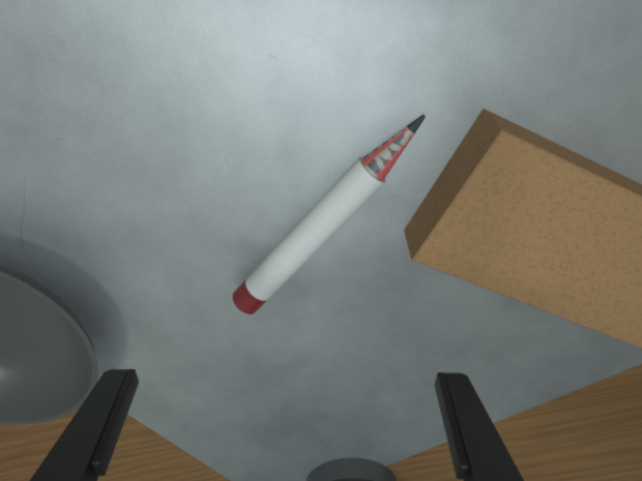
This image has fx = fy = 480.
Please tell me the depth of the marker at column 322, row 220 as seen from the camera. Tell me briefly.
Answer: The marker at column 322, row 220 sits about 213 millimeters away.
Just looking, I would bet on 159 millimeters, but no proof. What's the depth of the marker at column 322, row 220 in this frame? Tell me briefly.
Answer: 213 millimeters, roughly.
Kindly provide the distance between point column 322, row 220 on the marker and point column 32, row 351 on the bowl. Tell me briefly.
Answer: ~193 millimeters
